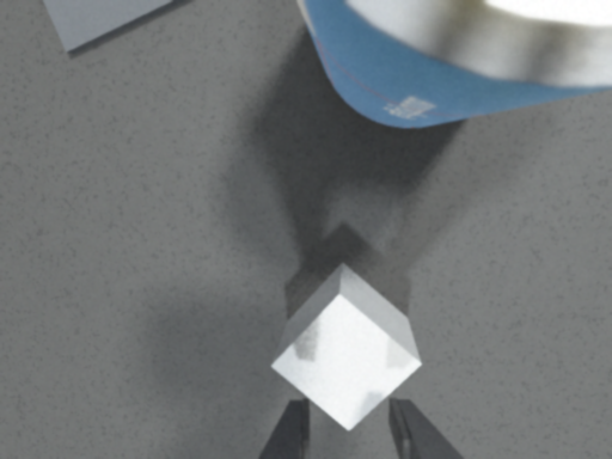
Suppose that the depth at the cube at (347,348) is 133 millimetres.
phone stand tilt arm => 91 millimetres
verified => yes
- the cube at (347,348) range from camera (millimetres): 133
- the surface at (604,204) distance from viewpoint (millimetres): 148
